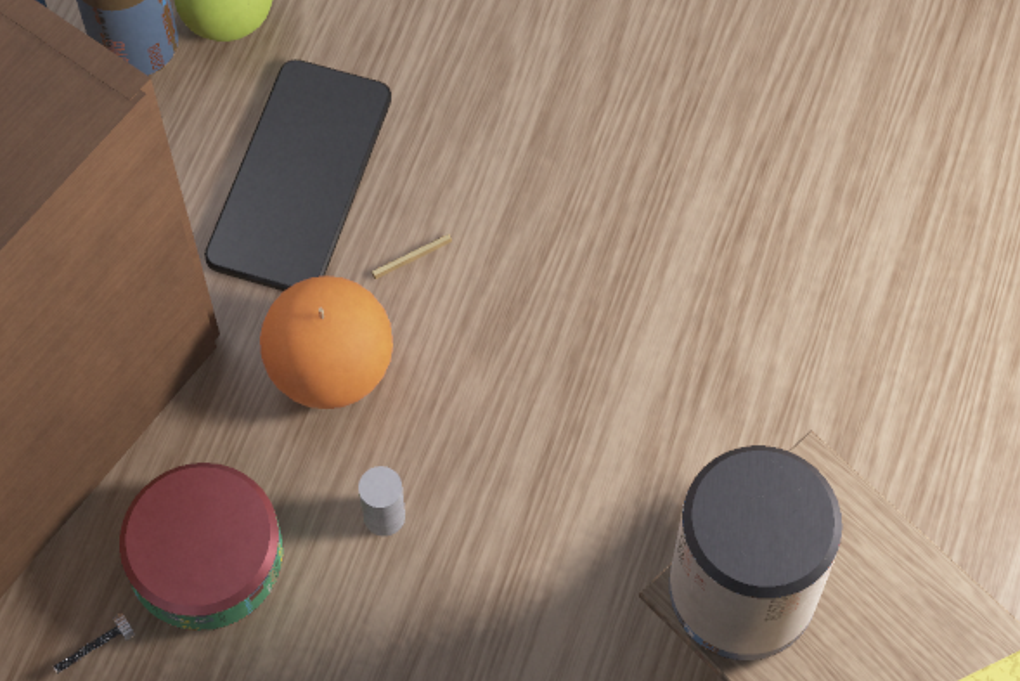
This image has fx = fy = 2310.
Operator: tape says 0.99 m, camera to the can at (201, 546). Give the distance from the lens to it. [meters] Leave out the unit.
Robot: 0.99
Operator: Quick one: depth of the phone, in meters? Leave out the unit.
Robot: 1.1
